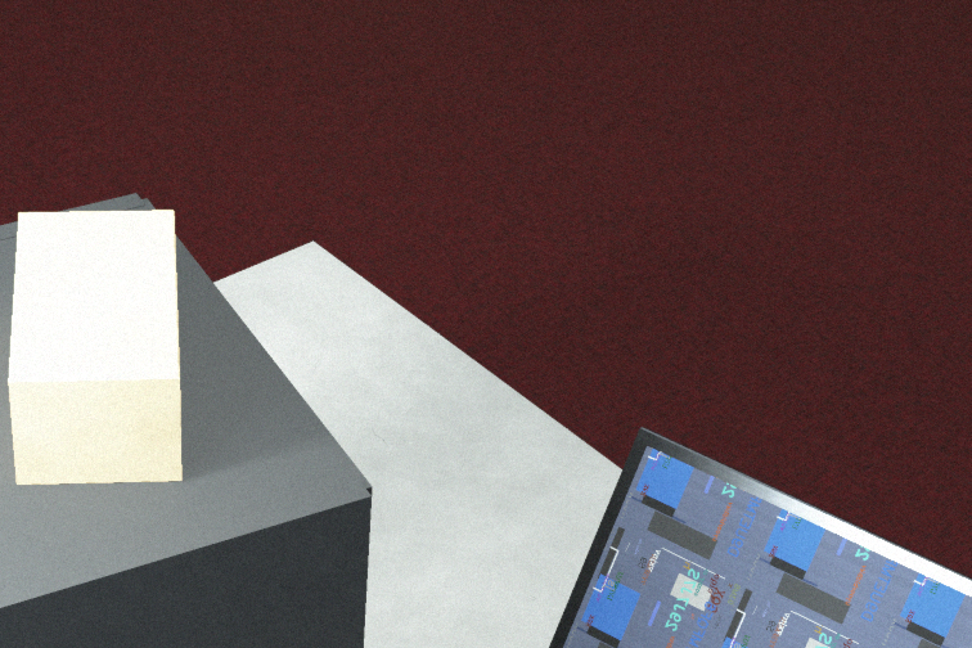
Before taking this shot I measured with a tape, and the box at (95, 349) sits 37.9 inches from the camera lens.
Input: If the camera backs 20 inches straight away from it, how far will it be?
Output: 57.9 inches
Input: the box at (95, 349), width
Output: 2.8 inches
